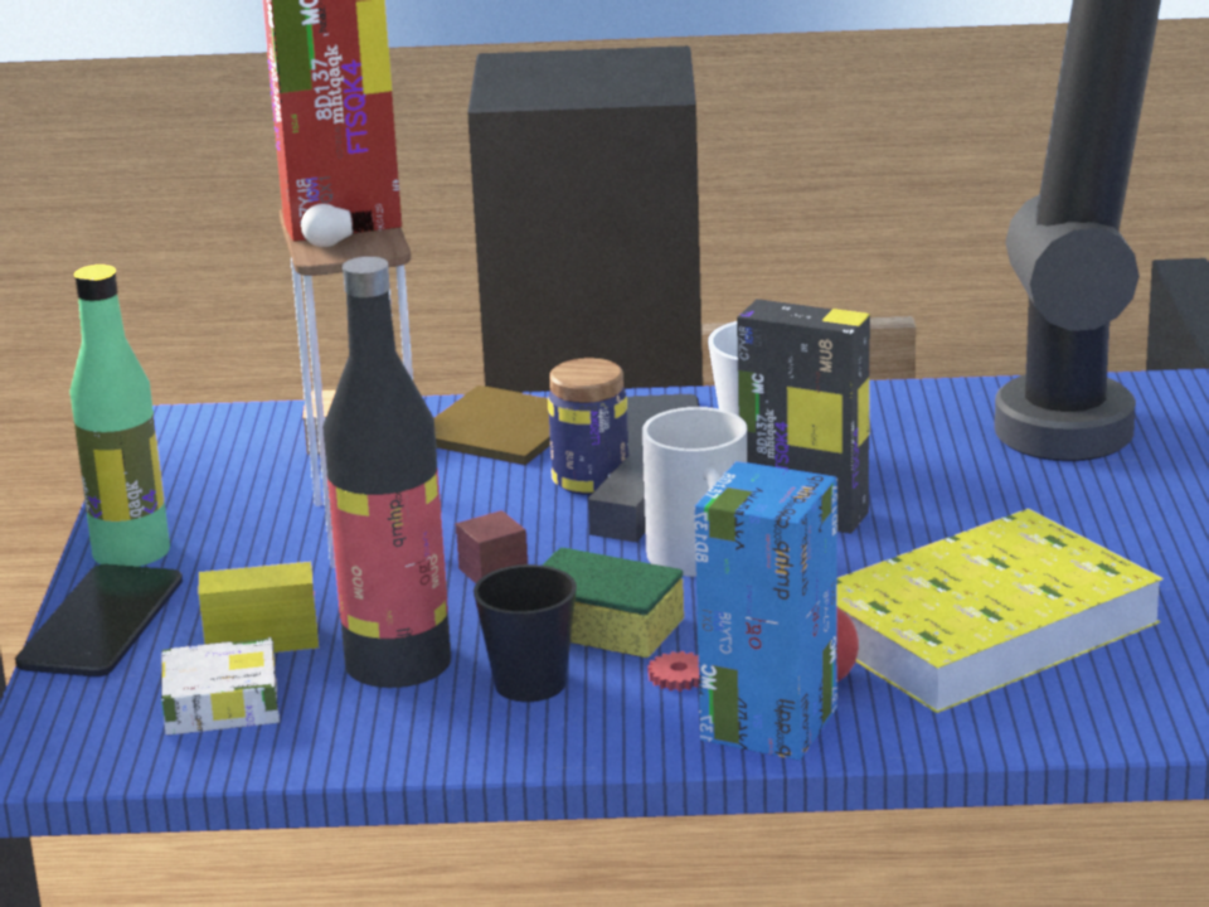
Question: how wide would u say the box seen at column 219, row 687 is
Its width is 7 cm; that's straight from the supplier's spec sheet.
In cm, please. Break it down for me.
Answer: True size ≈ 7.0 cm (given)
So the width is 7.0 cm.
